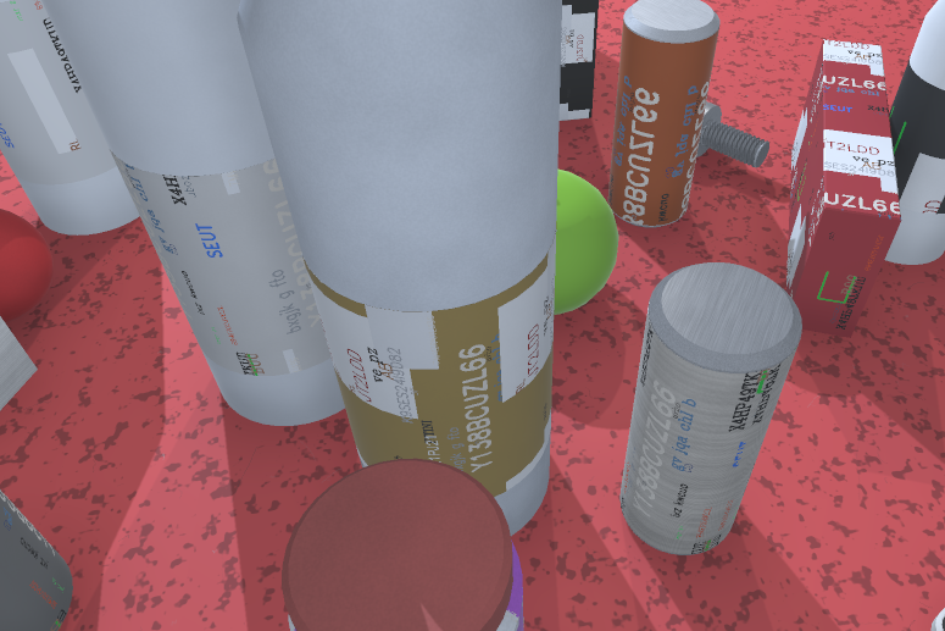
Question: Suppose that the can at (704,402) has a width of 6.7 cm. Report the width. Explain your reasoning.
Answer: Real size = 6.7 cm (from the question)
No estimate is needed, so the answer is 6.7 cm.
